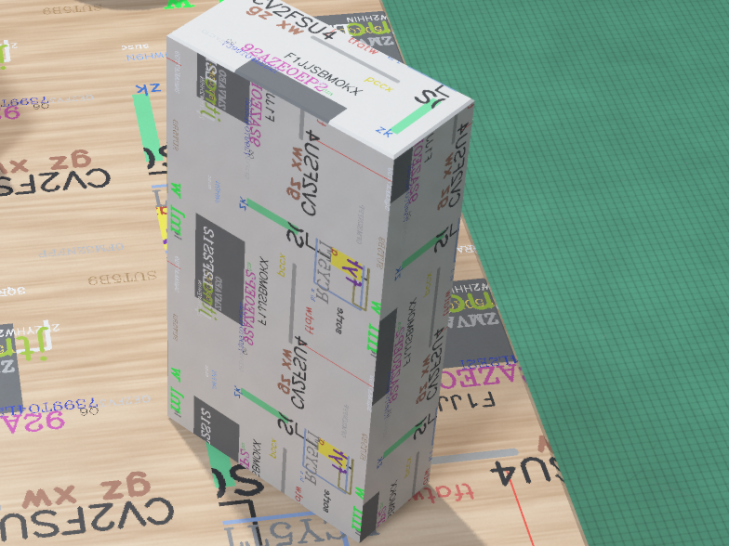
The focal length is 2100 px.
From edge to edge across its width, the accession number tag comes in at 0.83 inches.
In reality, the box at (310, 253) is 3.8 inches wide.
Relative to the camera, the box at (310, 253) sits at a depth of 25.5 inches.
